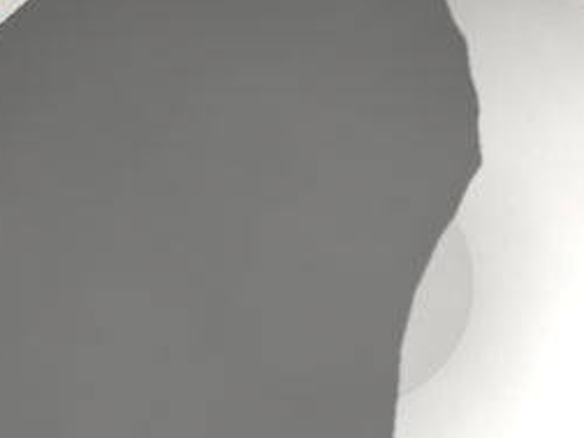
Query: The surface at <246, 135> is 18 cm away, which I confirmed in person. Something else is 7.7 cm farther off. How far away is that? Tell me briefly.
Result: That comes to 25.7 cm.
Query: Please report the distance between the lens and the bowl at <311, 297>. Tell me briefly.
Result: The depth is 18.6 cm.
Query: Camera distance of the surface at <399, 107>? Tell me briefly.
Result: It's 17.3 cm away.
